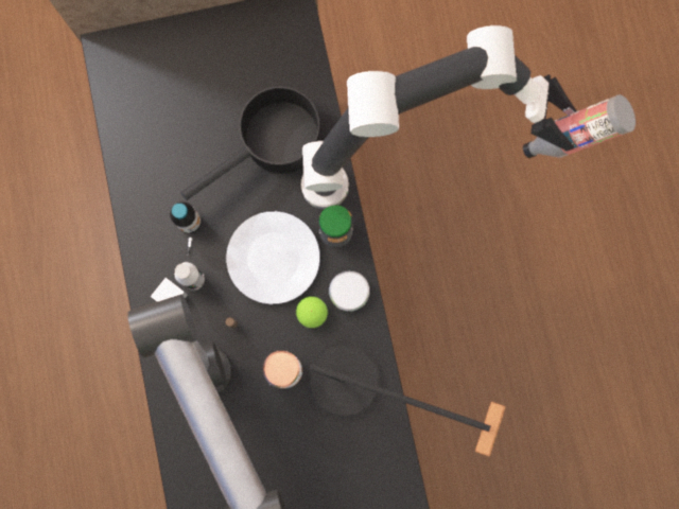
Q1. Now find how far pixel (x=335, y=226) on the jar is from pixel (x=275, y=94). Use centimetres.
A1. 34 cm

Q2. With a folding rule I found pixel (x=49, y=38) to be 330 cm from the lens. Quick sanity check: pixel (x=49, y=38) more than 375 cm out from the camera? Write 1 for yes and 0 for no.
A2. 0

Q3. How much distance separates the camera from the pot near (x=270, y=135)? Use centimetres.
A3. 221 cm

